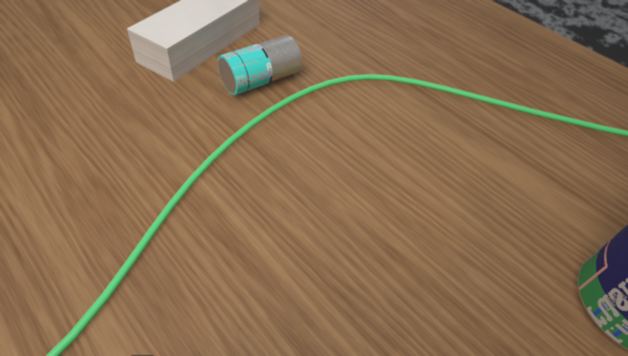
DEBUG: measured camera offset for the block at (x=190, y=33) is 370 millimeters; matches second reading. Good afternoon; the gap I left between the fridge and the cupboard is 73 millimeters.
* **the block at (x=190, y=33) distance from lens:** 370 millimeters
